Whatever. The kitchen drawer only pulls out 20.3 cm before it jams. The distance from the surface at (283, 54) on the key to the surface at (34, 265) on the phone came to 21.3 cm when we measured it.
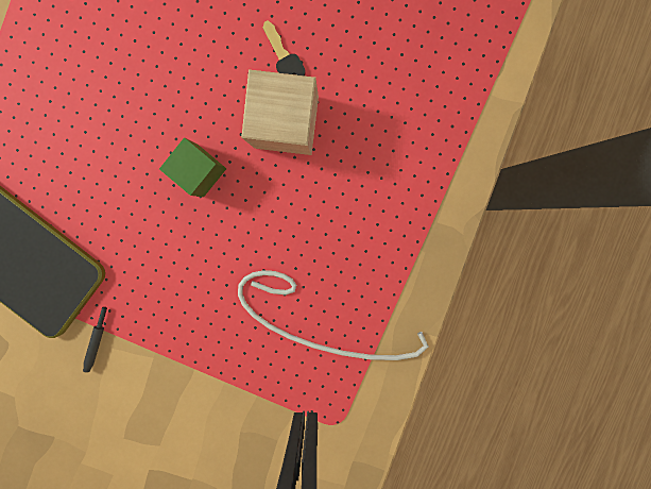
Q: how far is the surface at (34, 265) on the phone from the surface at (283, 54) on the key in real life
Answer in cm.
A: 21.3 cm
